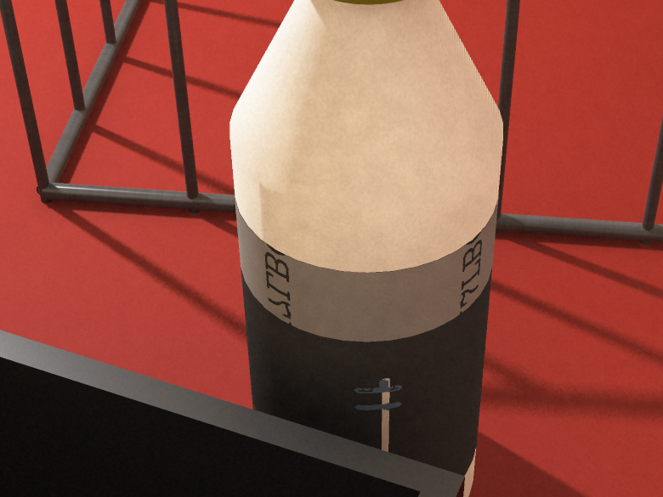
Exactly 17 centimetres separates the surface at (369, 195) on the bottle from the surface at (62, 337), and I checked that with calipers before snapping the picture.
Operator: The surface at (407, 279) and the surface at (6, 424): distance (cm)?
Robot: 10.4 centimetres
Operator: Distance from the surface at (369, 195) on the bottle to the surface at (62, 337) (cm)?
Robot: 17 centimetres
